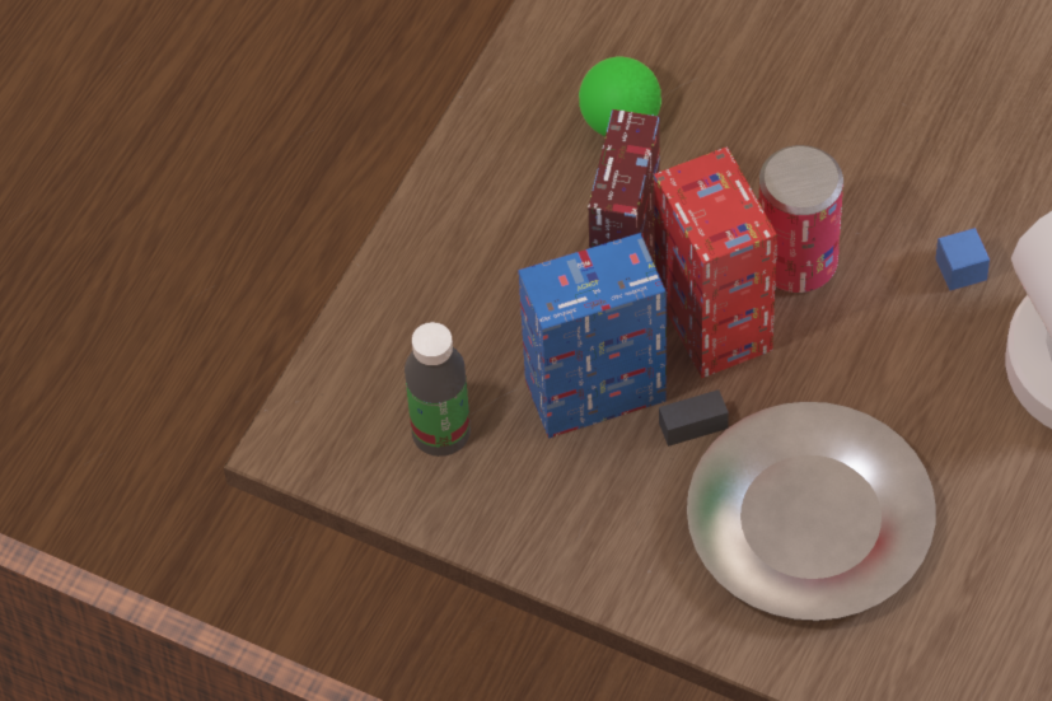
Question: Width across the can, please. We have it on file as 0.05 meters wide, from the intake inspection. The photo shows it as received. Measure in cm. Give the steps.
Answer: Real span ≈ 5.0 cm (from the question)
So the width is 5.0 cm.
